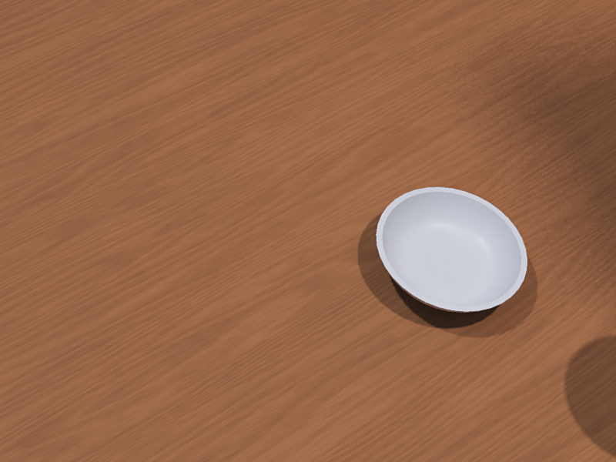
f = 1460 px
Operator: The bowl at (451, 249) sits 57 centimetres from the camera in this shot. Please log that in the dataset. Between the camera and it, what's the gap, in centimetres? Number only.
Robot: 57
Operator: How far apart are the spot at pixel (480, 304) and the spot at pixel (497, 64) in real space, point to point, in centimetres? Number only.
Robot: 14.1
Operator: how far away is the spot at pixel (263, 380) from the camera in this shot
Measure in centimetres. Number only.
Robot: 52
